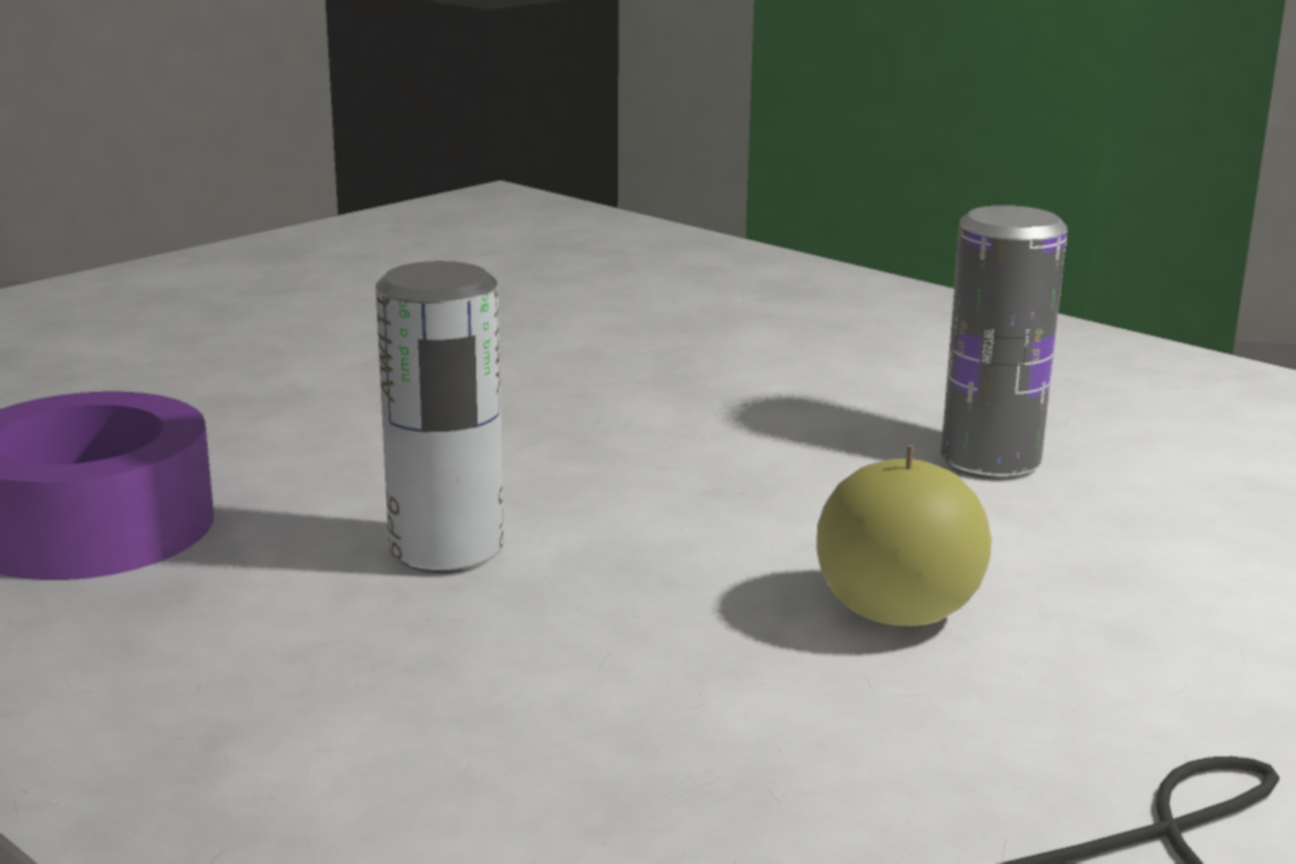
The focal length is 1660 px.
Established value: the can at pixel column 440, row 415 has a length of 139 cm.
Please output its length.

It looks closer to 139 millimetres, so I'd double-check that 139 cm.

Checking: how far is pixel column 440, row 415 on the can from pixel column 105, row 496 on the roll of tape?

approximately 155 millimetres

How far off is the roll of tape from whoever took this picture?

approximately 733 millimetres

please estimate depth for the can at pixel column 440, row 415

approximately 719 millimetres

